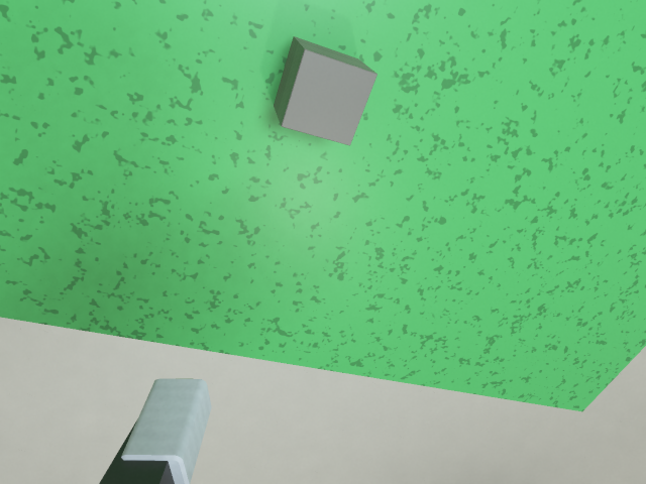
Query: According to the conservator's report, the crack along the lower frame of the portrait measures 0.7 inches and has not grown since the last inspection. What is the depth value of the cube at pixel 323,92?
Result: 9.6 inches
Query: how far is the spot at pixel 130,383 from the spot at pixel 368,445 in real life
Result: 38.8 inches
